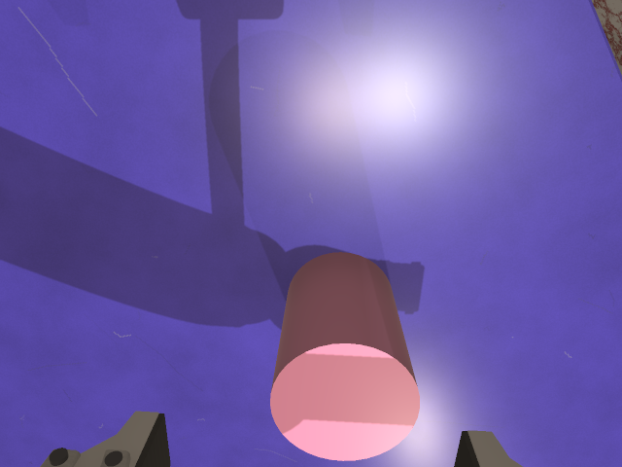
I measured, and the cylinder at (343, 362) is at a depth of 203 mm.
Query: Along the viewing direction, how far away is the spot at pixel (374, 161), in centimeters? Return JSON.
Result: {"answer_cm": 26.6}
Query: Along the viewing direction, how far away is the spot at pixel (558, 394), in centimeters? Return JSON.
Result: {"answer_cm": 32.5}
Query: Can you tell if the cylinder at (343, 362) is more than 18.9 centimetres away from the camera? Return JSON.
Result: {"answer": true}
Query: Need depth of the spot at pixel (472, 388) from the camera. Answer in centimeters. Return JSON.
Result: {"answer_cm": 32.6}
